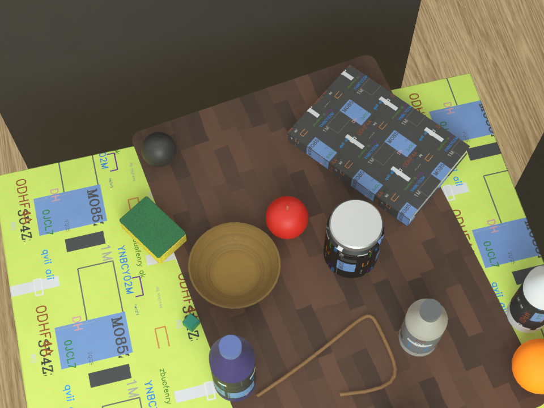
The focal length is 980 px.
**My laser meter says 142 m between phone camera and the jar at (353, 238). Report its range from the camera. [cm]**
About 142 centimetres, going by the photo. Is 142 m a typo?

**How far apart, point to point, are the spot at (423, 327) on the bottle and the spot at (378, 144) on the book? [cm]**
Looks like 34 centimetres.

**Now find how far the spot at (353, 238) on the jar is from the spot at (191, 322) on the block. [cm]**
That's roughly 28 centimetres.

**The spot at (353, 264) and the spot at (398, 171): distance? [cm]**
Roughly 19 centimetres in a straight line.

